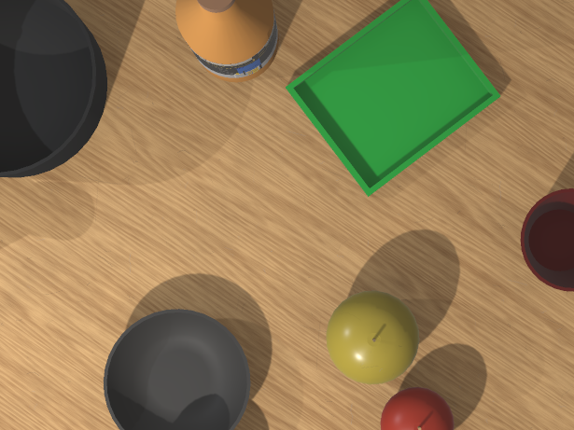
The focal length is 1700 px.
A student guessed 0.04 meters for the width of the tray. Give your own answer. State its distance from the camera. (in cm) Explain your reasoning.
True span ≈ 14.6 cm
Edges: (327, 141), (458, 41)
Span in pixels = sqrt((458 - 327)^2 + (141 - 41)^2) = 165 px
Distance = focal length * true span / span in pixels = 1700 * 14.6 / 165 = 150.4 cm
